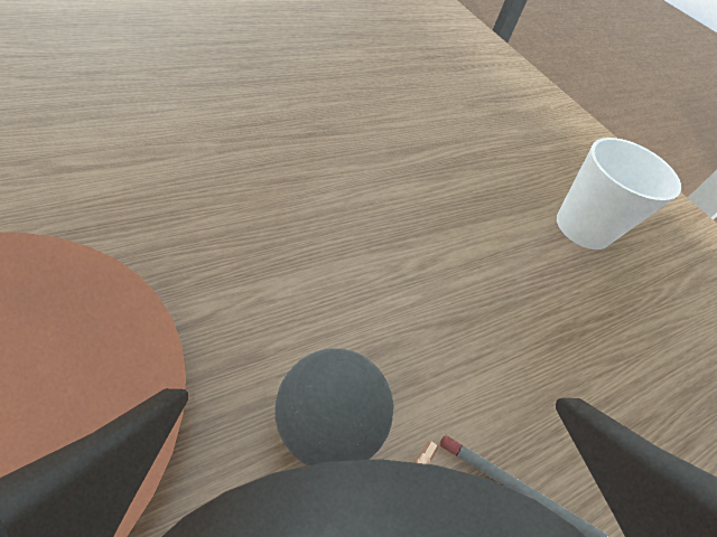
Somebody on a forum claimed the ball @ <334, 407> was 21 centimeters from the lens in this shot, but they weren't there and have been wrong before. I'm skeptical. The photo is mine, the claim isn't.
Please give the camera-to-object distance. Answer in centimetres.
23

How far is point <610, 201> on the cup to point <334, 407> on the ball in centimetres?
32

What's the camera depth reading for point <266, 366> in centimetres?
31

